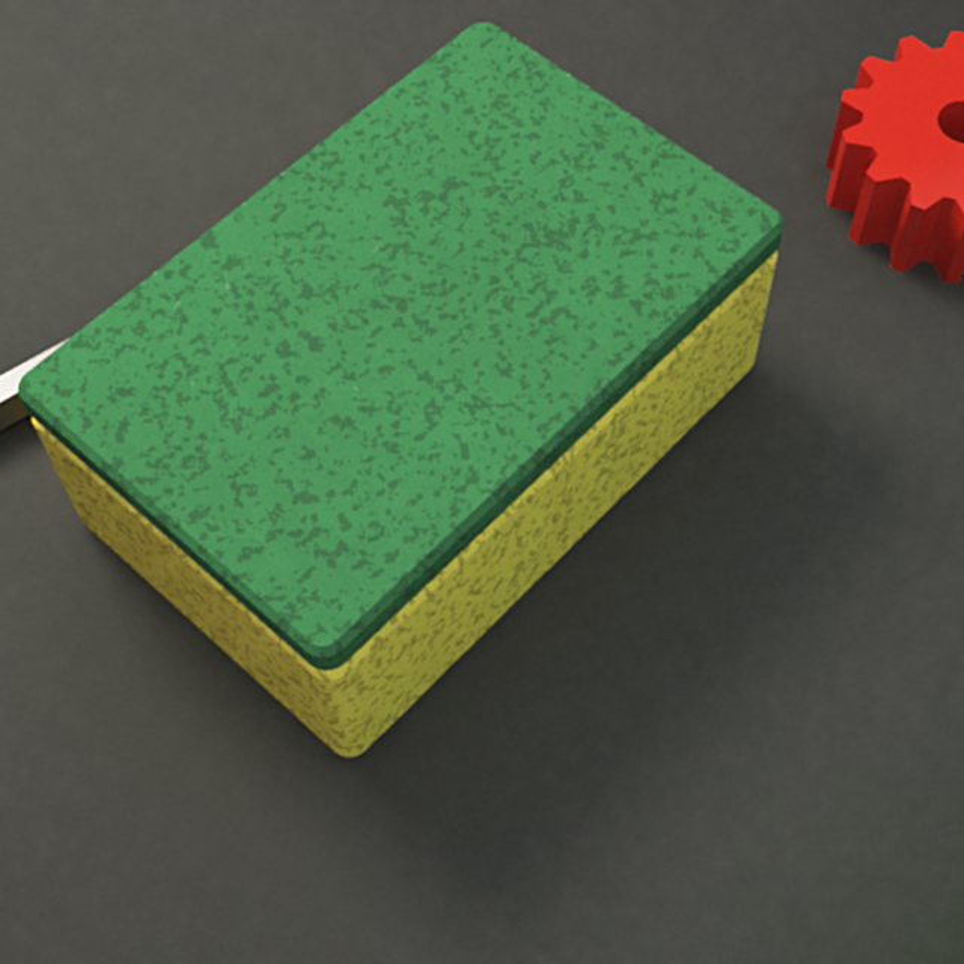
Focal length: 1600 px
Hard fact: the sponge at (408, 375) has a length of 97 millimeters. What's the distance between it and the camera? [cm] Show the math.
Actual size ~ 9.7 cm (given)
Endpoints: (163, 593), (640, 121)
Apparent size = sqrt((640 - 163)**2 + (593 - 121)**2) = 671 px
Depth = focal length * actual size / apparent size = 1600 * 9.7 / 671 = 23.1 cm
